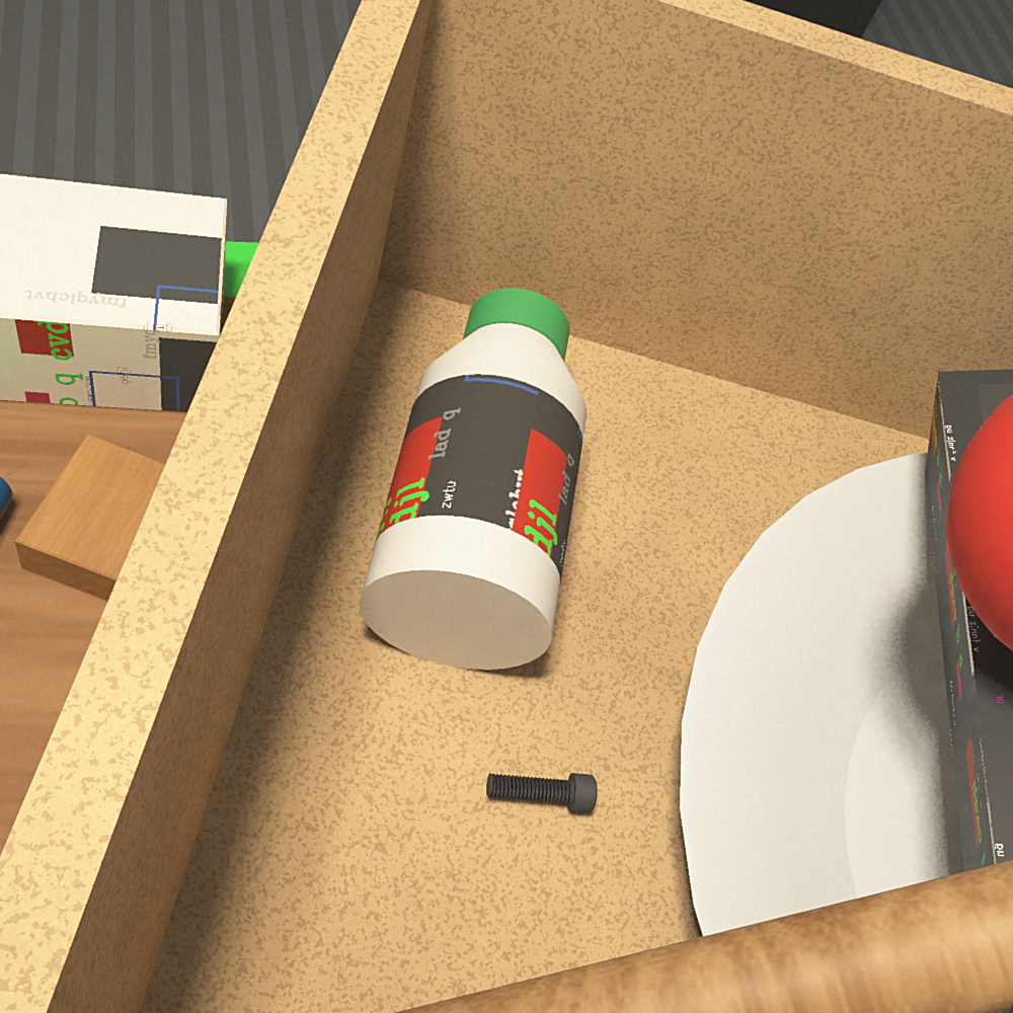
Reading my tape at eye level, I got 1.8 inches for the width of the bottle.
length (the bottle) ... 4.2 inches
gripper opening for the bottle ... 1.8 inches
